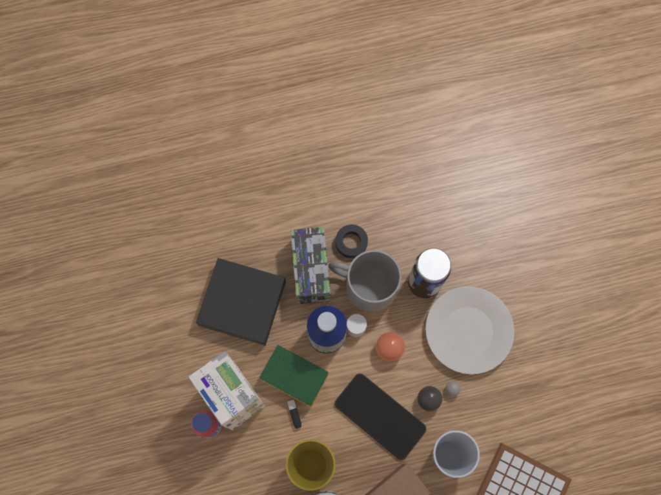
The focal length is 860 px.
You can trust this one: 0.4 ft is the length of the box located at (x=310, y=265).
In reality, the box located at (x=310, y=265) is 0.2 ft wide.
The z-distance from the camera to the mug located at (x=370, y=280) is 4.7 ft.
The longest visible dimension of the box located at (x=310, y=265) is 0.4 ft.
